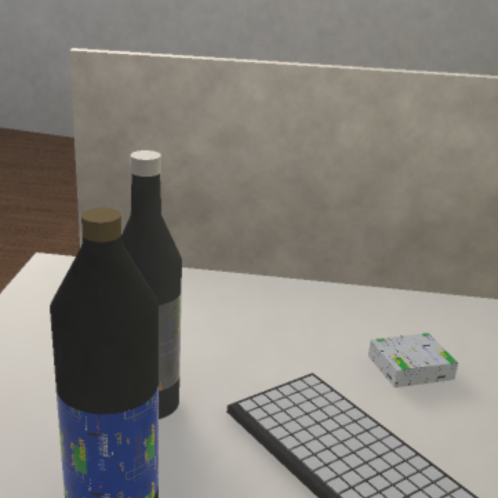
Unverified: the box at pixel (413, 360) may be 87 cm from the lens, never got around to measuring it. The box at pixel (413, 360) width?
9.5 cm
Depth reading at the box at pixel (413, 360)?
91.1 cm
